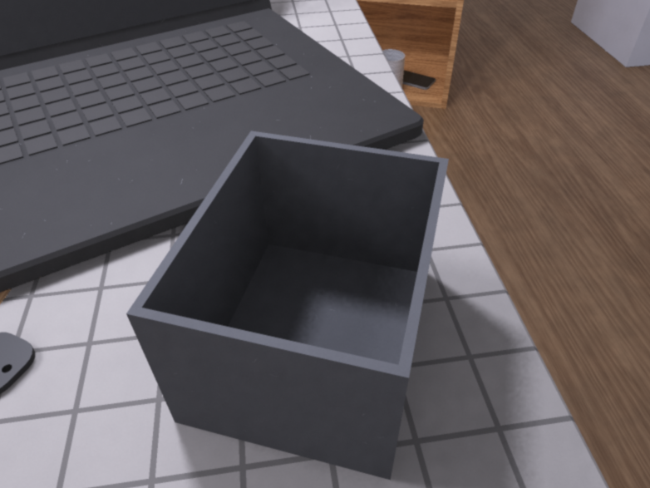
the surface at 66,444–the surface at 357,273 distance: 0.14 m.
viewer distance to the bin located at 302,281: 0.24 m.
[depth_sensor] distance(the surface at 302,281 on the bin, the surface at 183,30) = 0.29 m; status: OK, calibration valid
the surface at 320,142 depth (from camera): 0.22 m.
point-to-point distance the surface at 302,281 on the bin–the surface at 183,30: 0.29 m.
